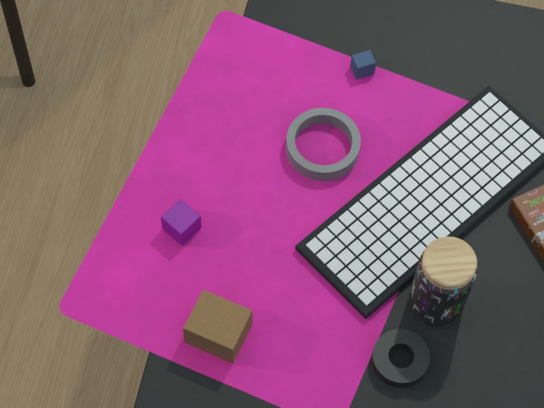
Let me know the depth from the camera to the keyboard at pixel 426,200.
1.77 metres

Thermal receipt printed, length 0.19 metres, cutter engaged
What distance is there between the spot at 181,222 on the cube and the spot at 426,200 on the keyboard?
0.32 metres

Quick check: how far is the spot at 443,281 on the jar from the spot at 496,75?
0.4 metres

